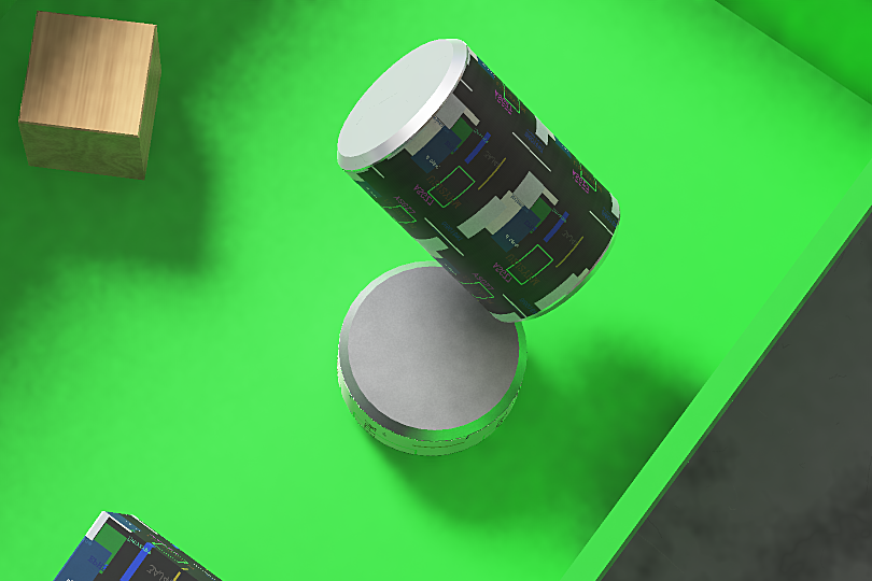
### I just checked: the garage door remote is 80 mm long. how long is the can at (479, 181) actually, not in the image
126 mm

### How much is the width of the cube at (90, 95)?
60 mm

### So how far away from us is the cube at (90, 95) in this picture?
1138 mm

